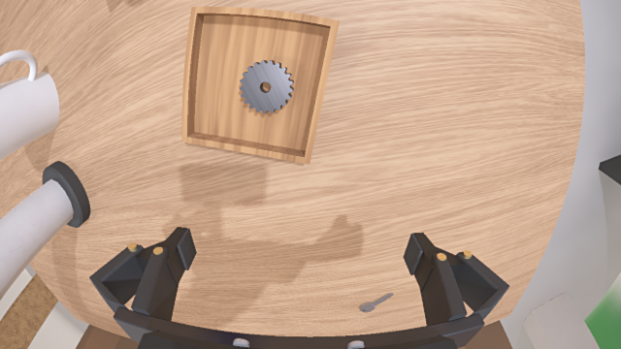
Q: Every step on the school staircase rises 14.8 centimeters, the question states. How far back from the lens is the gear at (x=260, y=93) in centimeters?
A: 15.7 centimeters.
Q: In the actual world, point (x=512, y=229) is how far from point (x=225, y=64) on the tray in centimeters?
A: 33 centimeters.
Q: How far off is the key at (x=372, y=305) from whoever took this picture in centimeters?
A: 26.8 centimeters.
